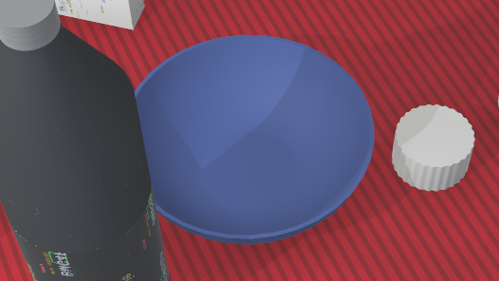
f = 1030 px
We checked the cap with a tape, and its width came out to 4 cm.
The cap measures 4 cm across.
